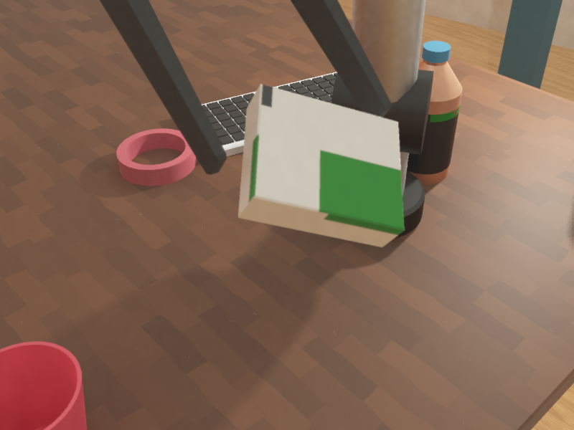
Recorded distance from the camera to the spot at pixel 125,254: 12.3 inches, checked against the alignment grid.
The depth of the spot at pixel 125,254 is 12.3 inches.
